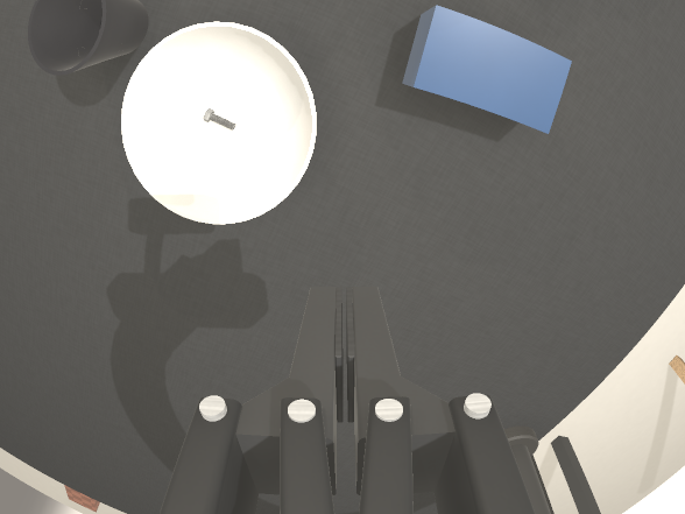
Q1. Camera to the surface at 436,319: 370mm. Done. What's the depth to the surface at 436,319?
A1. 370mm

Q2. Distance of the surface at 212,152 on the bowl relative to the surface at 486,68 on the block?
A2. roughly 211mm

